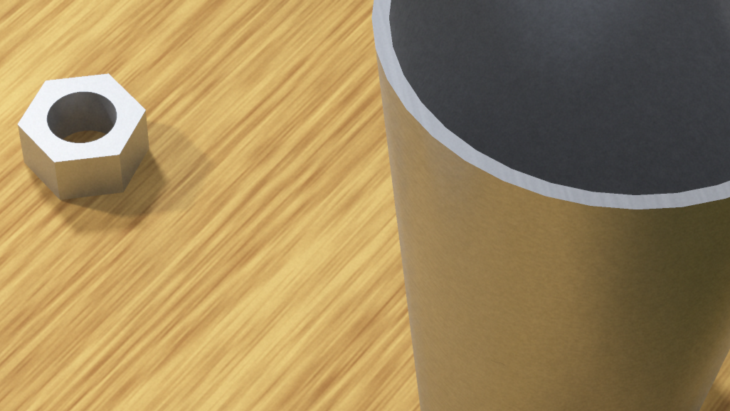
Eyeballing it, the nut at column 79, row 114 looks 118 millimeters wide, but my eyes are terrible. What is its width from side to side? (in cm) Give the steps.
Depth ~ 46.8 cm
Endpoints: (21, 144), (146, 129)
Apparent size = sqrt((146 - 21)**2 + (144 - 129)**2) = 126 px
Focal length ~ 2020 px
Physical size = depth * apparent size / focal length = 46.8 * 126 / 2020 = 2.9 cm
